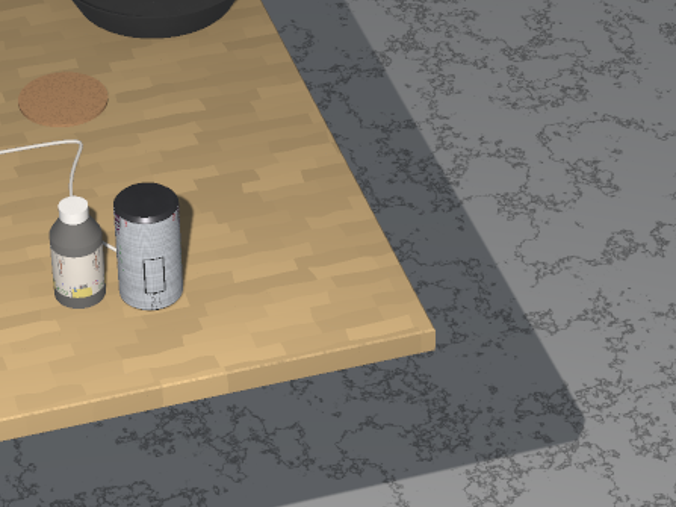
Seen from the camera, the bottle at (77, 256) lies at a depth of 2.5 m.
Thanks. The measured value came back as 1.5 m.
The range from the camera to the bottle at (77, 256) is 1.5 m.
